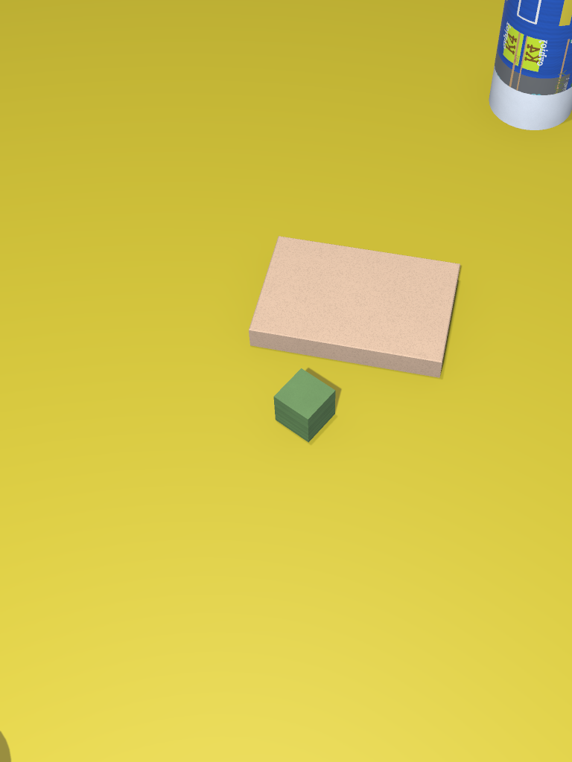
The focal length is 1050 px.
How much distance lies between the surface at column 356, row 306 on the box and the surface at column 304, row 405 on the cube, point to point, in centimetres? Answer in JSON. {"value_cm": 10.6}
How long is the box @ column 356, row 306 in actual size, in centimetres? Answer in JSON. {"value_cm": 14.8}
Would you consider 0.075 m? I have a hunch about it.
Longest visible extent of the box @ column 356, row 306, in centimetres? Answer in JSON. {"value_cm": 14.8}
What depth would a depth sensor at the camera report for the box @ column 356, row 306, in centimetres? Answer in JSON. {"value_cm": 81}
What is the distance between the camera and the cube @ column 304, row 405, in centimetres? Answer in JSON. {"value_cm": 74.8}
